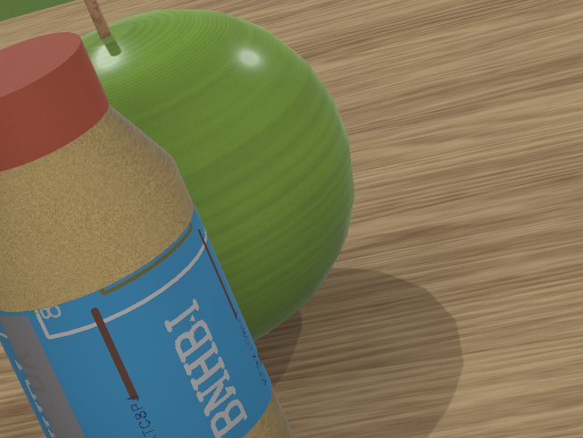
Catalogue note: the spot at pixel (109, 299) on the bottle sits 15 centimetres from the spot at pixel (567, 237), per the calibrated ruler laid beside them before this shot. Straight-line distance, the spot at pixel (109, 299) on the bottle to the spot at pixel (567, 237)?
15 centimetres
